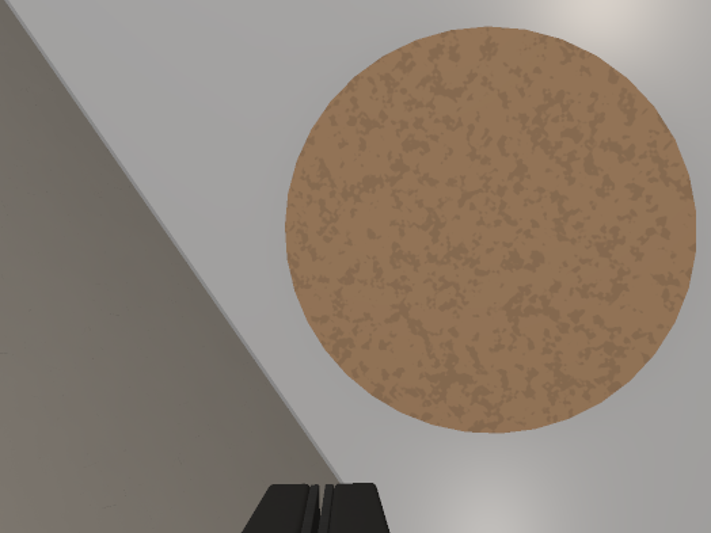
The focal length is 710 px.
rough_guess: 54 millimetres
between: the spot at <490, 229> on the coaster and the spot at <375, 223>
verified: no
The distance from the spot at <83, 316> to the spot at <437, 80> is 452 millimetres.
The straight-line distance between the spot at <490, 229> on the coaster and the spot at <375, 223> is 25 millimetres.
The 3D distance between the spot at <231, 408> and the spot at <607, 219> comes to 519 millimetres.
